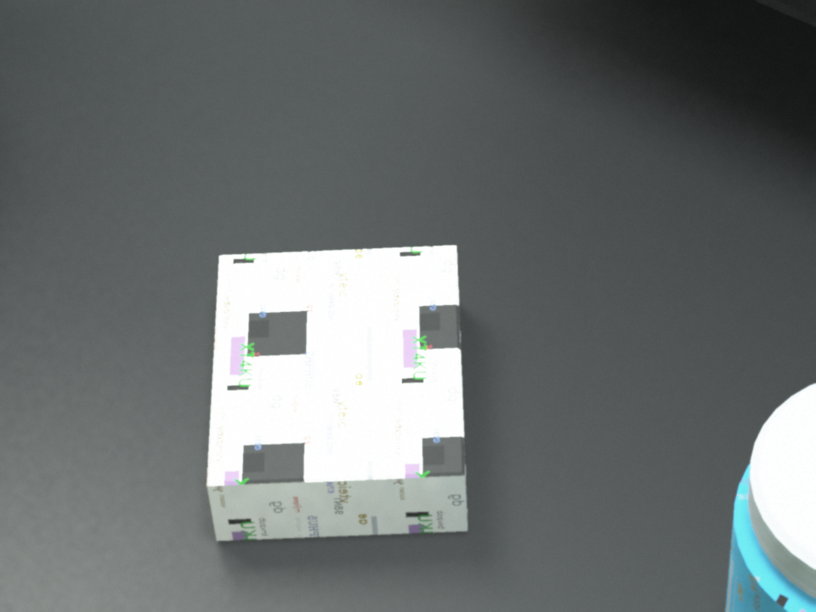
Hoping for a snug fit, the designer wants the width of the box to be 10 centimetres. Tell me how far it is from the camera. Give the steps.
Real size ≈ 7.3 cm
Opposite edges: (211, 398), (461, 388)
Apparent size = sqrt((461 - 211)^2 + (398 - 388)^2) = 250 px
Focal length ≈ 2400 px
Distance = focal length * real size / apparent size = 2400 * 7.3 / 250 = 70.1 cm
